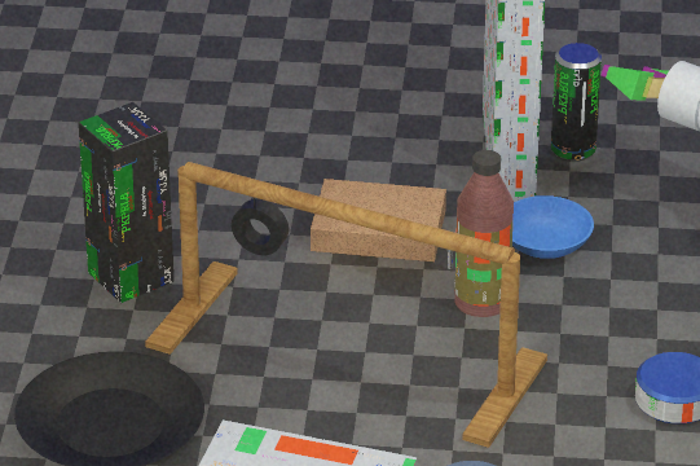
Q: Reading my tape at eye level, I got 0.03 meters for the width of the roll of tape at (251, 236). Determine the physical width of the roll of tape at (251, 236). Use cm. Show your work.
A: Physical span ~ 3.0 cm (your figure)
There's nothing to calculate: the width is 3.0 cm.
